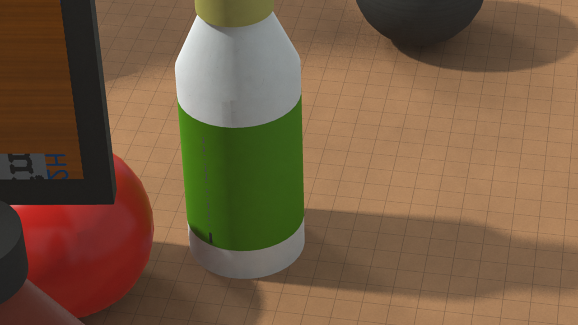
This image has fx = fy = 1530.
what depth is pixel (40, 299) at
38.6 centimeters.
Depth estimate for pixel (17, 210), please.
57.1 centimeters.
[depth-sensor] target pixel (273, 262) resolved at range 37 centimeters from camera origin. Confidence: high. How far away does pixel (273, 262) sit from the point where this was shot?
37 centimeters.
